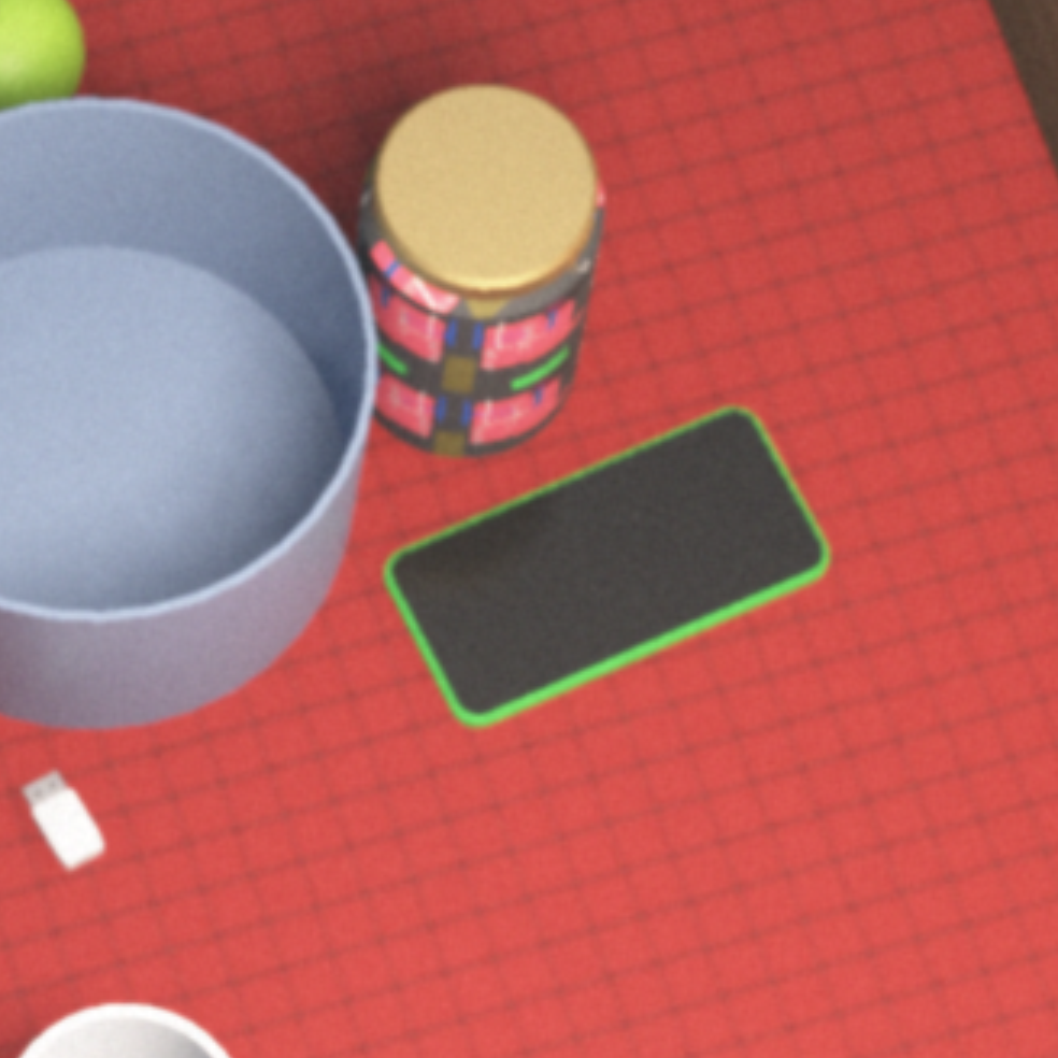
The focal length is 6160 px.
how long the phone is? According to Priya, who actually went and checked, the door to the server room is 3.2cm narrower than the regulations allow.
~15cm
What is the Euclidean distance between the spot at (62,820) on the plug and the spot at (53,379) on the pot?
~17cm
